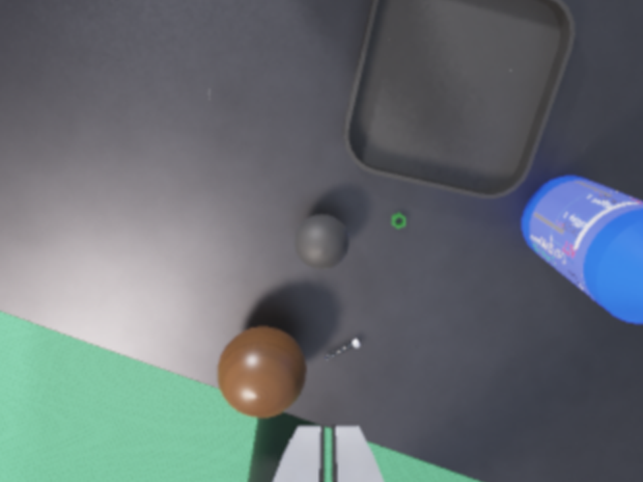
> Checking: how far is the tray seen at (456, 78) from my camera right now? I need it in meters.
Around 0.366 metres
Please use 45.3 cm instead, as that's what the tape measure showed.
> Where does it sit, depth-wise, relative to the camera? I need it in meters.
0.453 metres
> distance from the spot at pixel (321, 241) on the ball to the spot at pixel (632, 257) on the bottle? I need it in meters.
Around 0.231 metres
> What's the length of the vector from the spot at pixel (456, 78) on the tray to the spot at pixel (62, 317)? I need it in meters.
Around 0.426 metres
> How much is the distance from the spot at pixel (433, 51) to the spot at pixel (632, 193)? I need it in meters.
Around 0.233 metres
